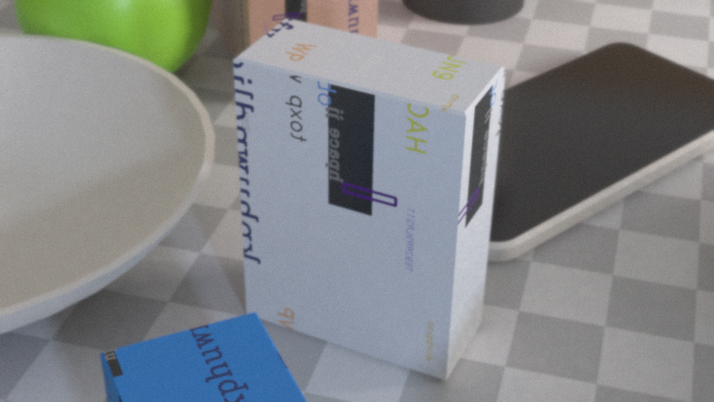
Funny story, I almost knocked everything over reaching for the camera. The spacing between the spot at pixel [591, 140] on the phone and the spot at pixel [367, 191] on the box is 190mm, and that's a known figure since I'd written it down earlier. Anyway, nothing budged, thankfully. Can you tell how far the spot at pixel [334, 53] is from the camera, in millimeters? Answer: 389mm
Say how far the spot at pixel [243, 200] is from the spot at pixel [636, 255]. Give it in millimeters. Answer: 175mm
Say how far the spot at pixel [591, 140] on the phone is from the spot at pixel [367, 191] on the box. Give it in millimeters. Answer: 190mm
